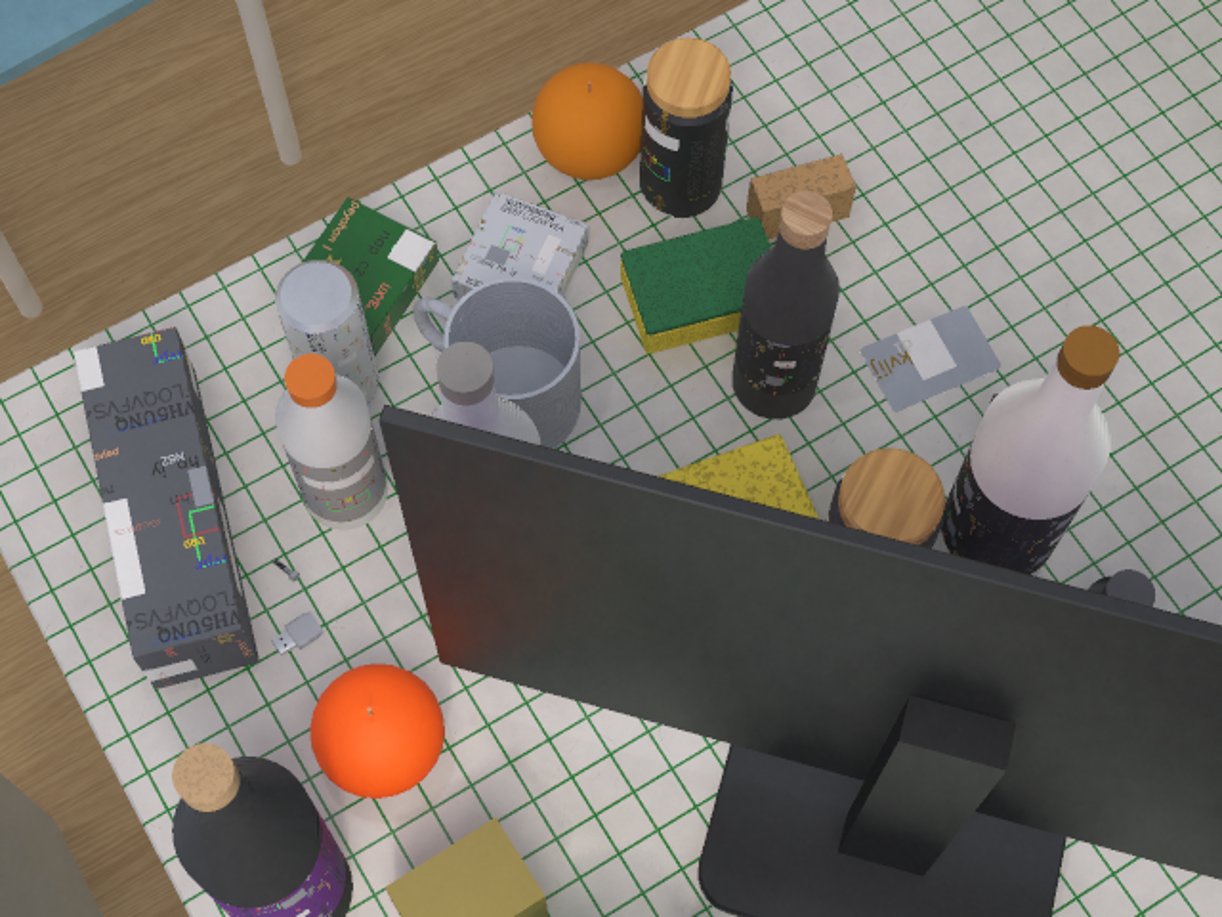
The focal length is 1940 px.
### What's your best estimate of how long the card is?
8.4 cm.

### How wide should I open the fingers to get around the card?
5.1 cm.

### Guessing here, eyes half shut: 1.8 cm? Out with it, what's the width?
5.1 cm.

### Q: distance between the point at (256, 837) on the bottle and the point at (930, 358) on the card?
60.8 cm.

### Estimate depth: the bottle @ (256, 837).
100.9 cm.

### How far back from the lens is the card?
136.9 cm.

